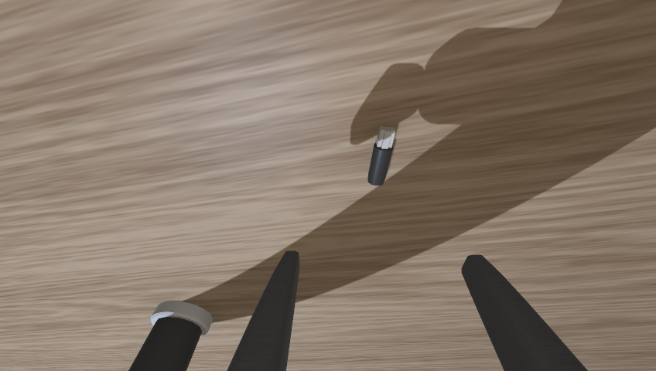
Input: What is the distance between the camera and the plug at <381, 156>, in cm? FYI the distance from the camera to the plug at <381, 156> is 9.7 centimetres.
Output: 9.7
